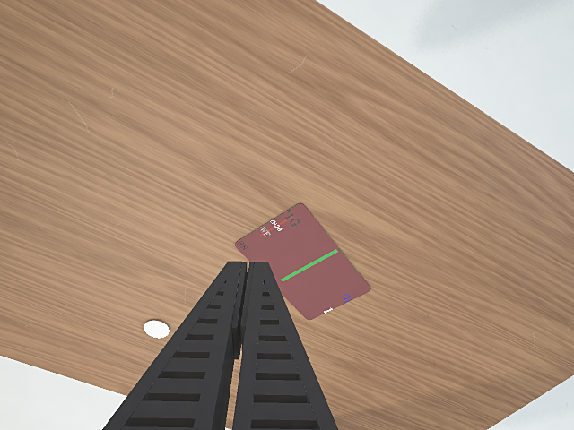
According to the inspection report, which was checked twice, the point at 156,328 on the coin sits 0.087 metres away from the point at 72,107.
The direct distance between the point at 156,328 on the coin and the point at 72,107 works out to 0.087 metres.
